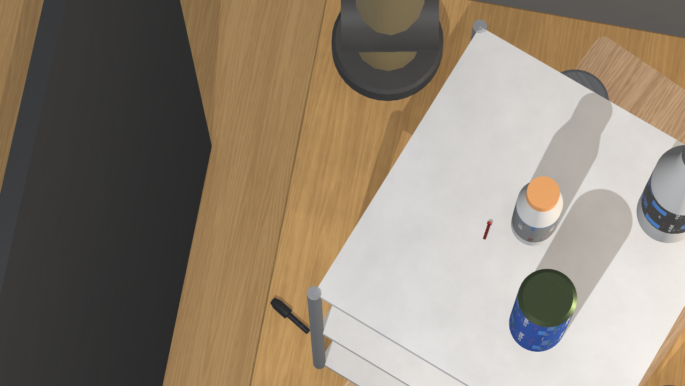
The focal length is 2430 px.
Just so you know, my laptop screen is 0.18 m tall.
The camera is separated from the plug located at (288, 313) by 2.69 m.
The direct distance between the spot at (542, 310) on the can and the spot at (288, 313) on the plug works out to 0.58 m.
